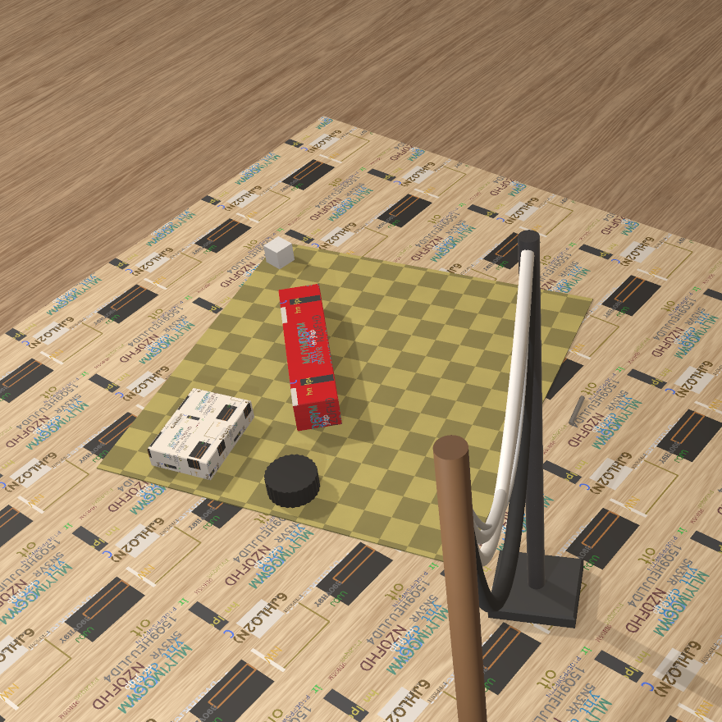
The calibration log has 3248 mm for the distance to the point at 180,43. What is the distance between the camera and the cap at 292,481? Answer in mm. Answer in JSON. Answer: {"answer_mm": 1143}
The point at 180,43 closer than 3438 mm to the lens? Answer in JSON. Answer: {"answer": true}
